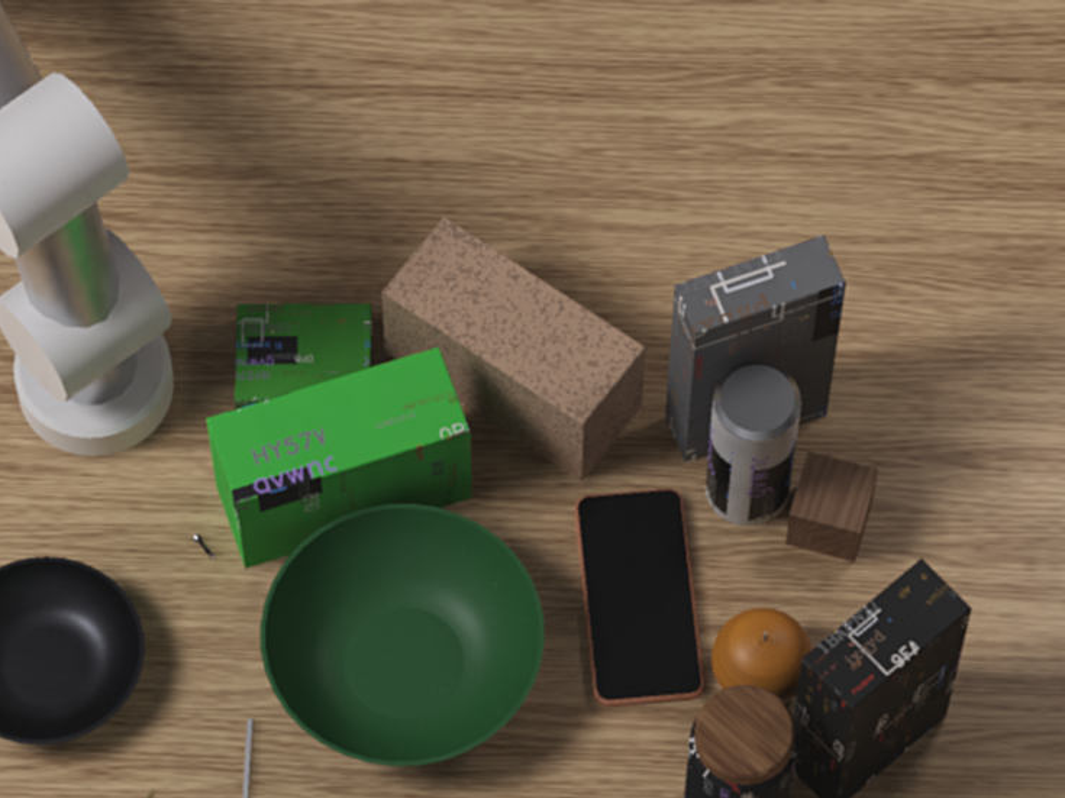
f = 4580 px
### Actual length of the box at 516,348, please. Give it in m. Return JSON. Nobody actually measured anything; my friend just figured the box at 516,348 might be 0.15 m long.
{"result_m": 0.17}

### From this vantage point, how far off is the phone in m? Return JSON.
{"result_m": 2.86}

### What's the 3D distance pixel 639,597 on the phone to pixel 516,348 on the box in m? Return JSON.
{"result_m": 0.17}

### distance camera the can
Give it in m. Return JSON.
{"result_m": 2.77}

